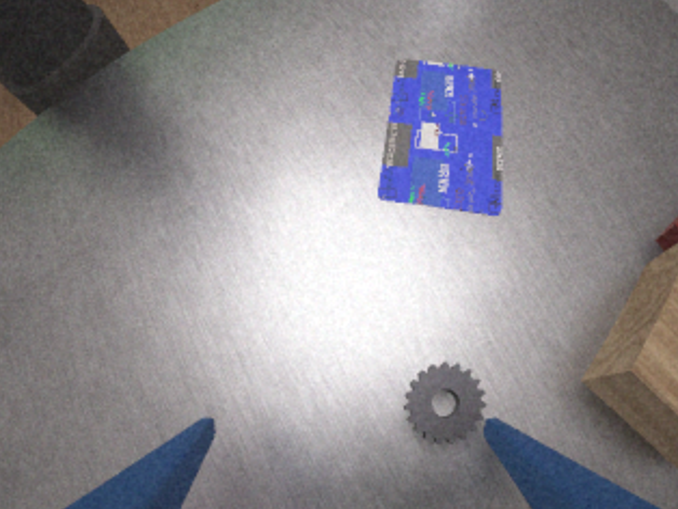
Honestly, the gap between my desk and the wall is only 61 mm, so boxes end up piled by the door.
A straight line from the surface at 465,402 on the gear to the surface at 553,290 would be 62 mm long.
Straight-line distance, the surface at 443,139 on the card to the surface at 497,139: 26 mm.
